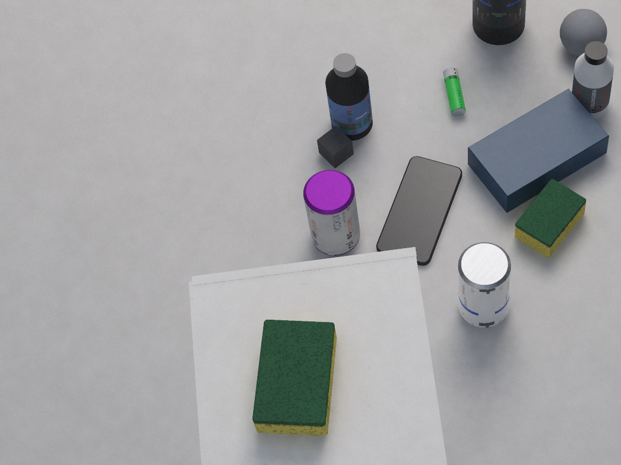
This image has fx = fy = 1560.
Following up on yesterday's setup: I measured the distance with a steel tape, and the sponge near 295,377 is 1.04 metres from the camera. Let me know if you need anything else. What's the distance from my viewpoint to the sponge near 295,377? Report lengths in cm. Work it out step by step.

Depth ≈ 104.0 cm (as stated)
So the depth is 104.0 cm.
